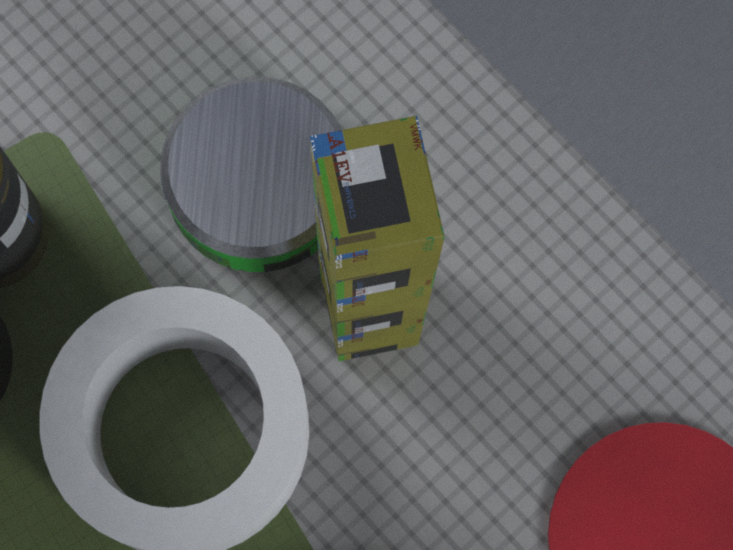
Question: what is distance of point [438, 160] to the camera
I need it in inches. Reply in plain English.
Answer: About 28.2in from the camera.

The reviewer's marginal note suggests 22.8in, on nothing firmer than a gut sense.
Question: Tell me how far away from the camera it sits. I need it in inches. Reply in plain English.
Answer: Its depth is about 28.2in.

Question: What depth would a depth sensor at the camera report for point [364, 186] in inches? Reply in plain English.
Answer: Approximately 20.1in.

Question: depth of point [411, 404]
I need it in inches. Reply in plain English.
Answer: Looks like 27.1in.

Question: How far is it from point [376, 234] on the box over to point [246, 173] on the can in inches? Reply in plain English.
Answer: Around 7.2in.

